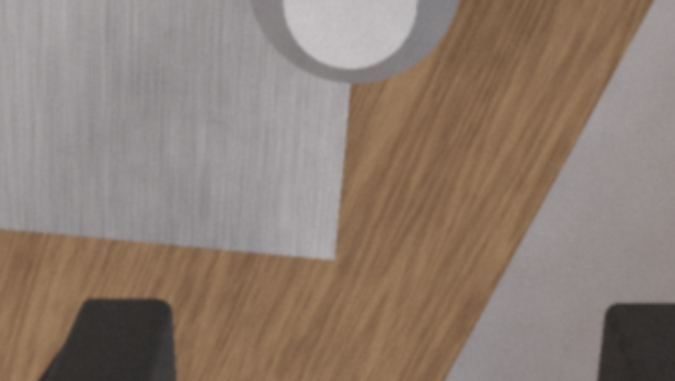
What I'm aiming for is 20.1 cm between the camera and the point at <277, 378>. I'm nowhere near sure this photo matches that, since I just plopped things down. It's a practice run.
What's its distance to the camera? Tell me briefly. The camera sees the point at <277, 378> at a depth of 44.1 cm.
